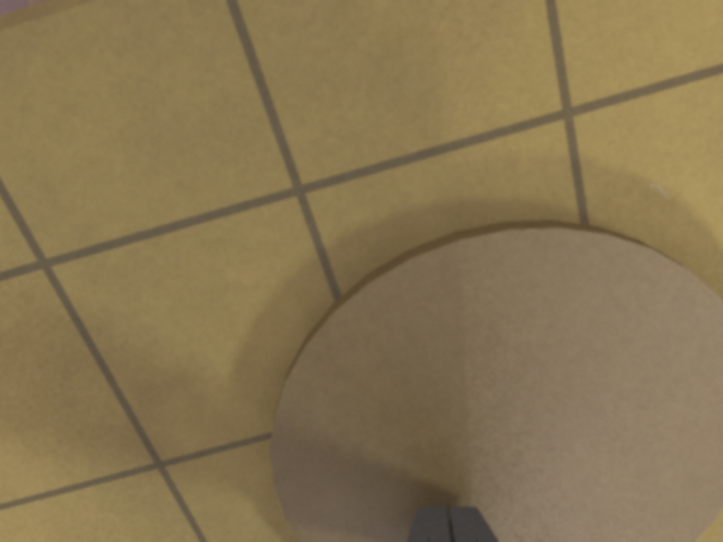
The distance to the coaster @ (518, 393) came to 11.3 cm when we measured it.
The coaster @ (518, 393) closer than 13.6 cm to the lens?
yes
